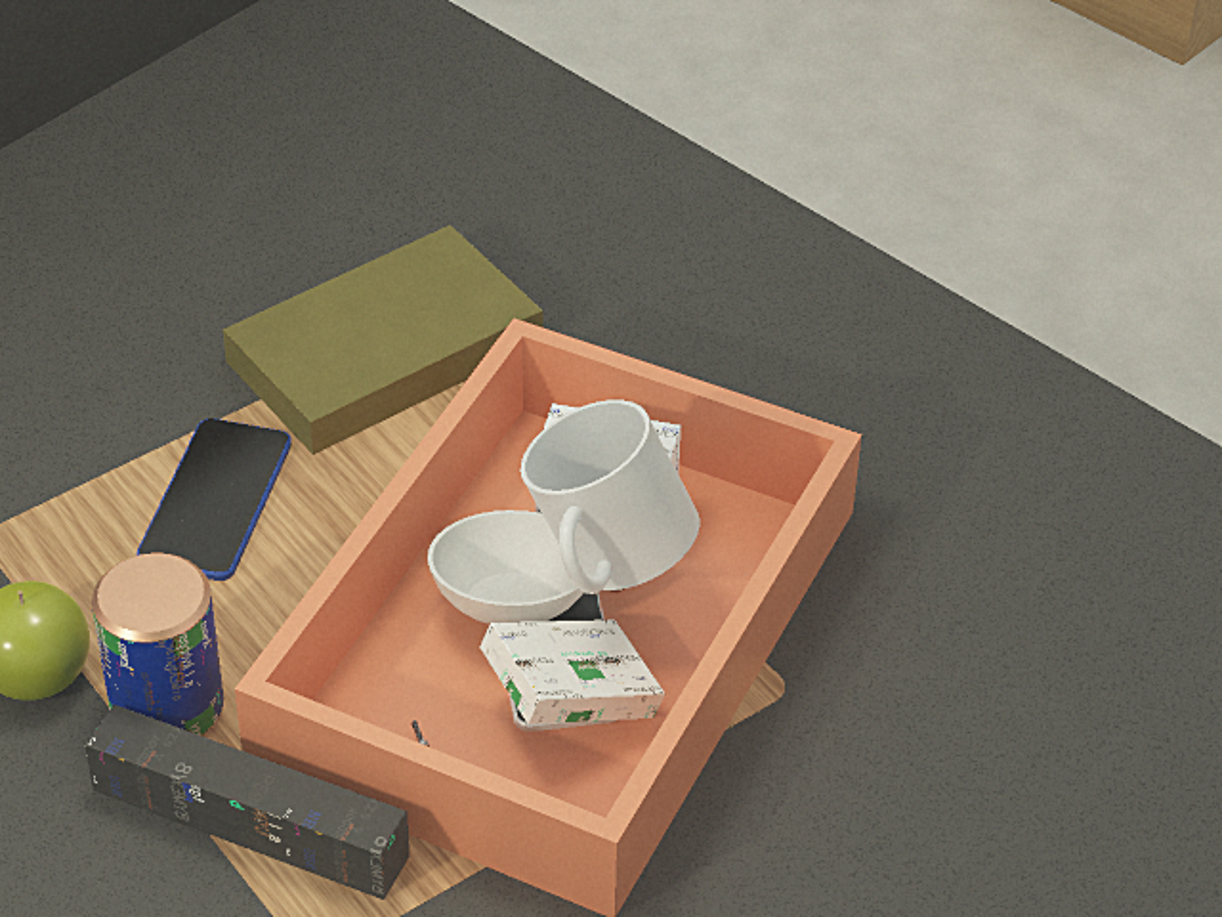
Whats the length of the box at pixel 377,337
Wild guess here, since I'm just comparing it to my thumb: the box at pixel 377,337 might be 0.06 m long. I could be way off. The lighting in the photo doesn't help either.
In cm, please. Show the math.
Depth: about 199.7 cm
Edges: (258, 397), (505, 276)
Apparent size = sqrt((505 - 258)^2 + (397 - 276)^2) = 275 px
Focal length: about 2760 px
Physical size = depth * apparent size / focal length = 199.7 * 275 / 2760 = 19.9 cm
